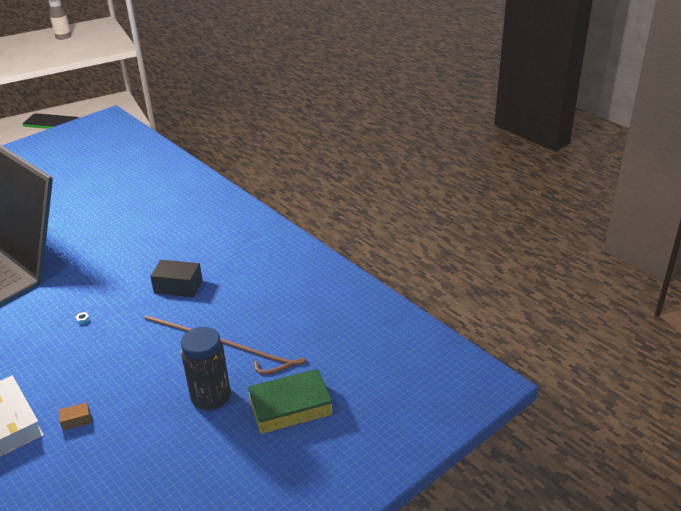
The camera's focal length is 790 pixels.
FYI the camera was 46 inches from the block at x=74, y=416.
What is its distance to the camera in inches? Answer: 46 inches
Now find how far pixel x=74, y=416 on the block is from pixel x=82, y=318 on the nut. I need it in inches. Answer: 9.7 inches
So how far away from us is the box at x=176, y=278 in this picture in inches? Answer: 54.6 inches
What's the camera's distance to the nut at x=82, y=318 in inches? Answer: 54 inches
